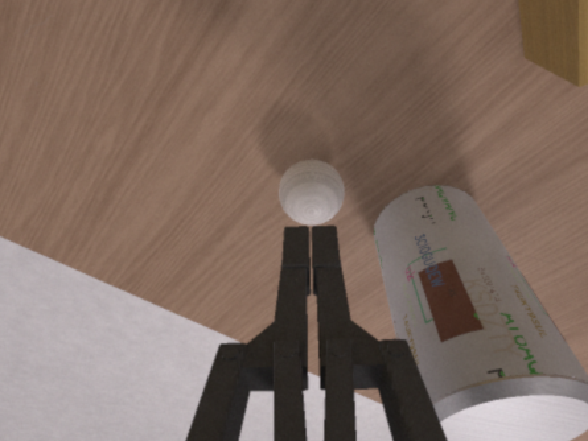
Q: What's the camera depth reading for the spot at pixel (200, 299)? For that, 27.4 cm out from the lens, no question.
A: 27.4 cm.
